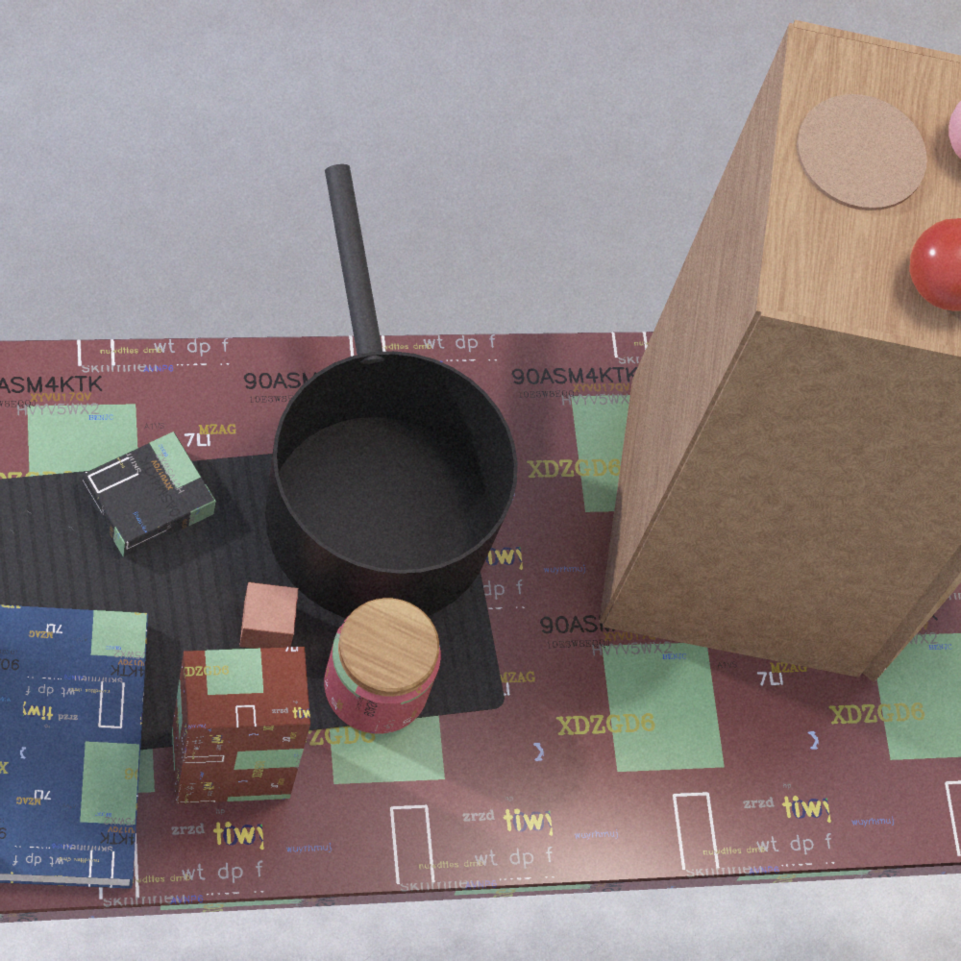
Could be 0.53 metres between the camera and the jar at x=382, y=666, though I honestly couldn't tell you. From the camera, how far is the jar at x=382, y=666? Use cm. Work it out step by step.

True span ≈ 8.4 cm
Opposite edges: (332, 649), (432, 682)
Span in pixels = √((432 - 332)² + (682 - 649)²) = 105 px
Focal length ≈ 2720 px
Depth = focal length · true span / span in pixels = 2720 · 8.4 / 105 = 217.6 cm
